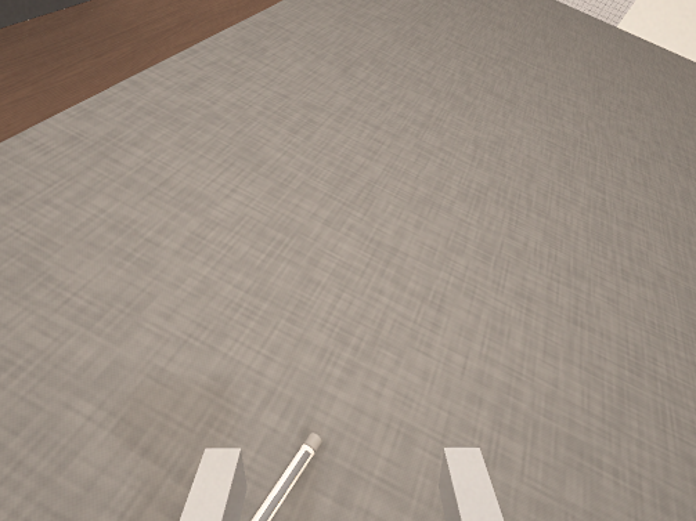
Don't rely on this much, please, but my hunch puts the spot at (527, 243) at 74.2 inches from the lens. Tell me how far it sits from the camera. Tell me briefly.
Roughly 16.9 inches from the viewpoint.
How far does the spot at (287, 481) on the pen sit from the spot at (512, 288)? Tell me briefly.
Close to 10.1 inches.
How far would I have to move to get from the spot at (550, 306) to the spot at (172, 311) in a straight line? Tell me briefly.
Straight line: 12.5 inches.
